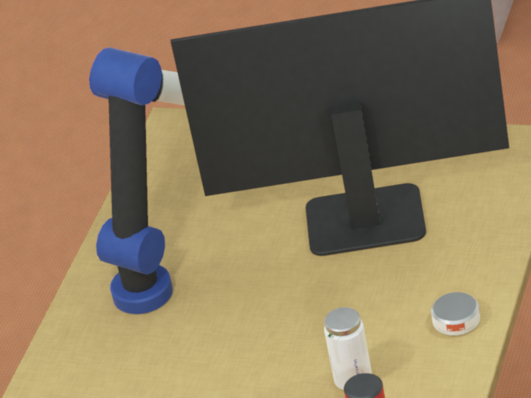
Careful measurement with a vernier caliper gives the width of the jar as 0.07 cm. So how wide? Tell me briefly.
0.07 cm can't be right. It looks like about 0.07 metres.
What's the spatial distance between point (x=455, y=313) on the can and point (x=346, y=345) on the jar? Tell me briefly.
Roughly 0.24 metres.
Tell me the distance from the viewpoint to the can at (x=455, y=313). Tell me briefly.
The depth is 4.22 metres.
